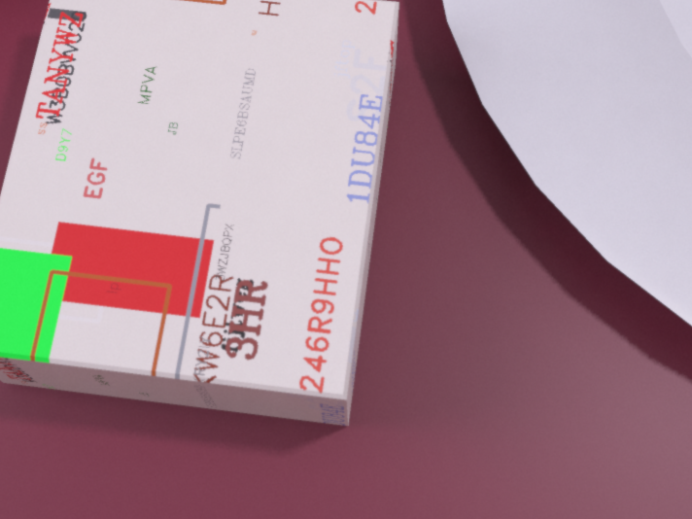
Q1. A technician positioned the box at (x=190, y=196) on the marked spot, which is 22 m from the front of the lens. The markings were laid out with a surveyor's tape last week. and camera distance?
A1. That 22 m doesn't fit this picture. I'd estimate 22 cm.

